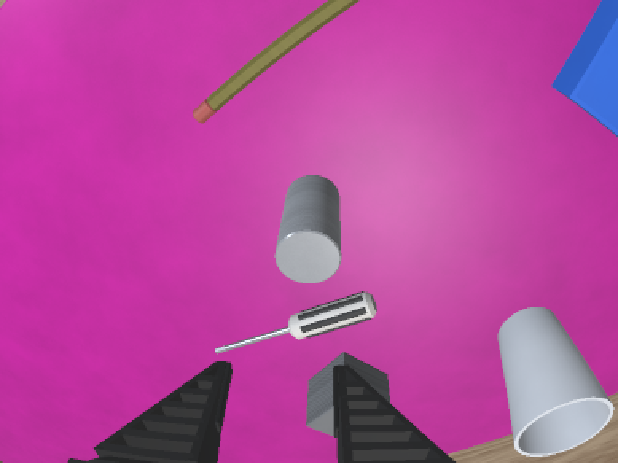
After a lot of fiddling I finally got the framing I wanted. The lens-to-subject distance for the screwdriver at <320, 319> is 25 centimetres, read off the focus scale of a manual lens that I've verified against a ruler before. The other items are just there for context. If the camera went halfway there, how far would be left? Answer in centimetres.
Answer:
12.5 centimetres
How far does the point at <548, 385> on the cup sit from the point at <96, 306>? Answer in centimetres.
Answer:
29.2 centimetres
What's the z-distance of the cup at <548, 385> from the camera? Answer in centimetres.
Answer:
19.9 centimetres
